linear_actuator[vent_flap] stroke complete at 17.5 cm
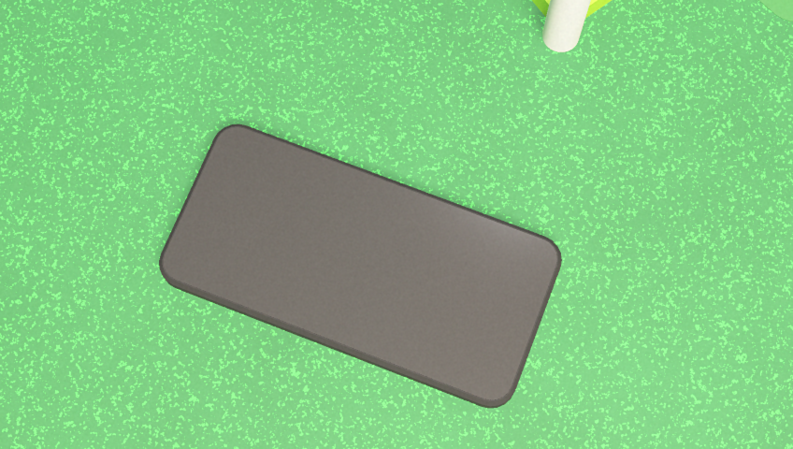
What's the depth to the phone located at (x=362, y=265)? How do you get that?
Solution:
True span ≈ 14.3 cm
Endpoints: (186, 198), (537, 330)
Span in the image = sqrt((537 - 186)^2 + (330 - 198)^2) = 375 px
Focal length ≈ 1330 px
Distance = focal length * true span / span in the image = 1330 * 14.3 / 375 = 50.7 cm
